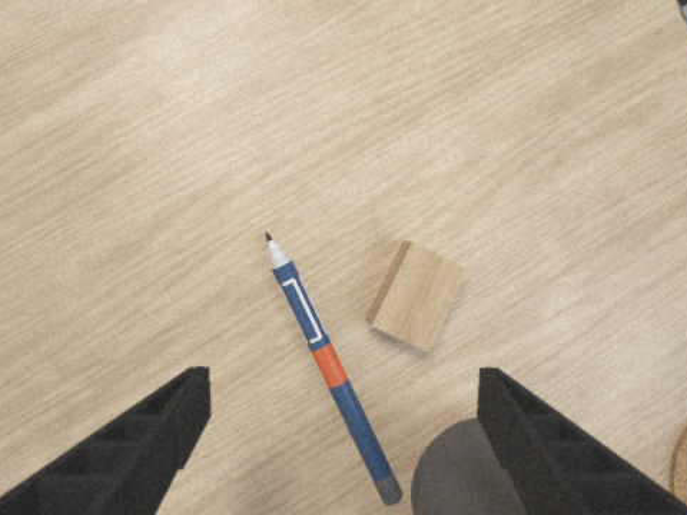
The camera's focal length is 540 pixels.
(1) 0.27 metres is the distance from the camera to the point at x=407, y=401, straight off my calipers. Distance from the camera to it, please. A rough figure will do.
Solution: 0.27 metres
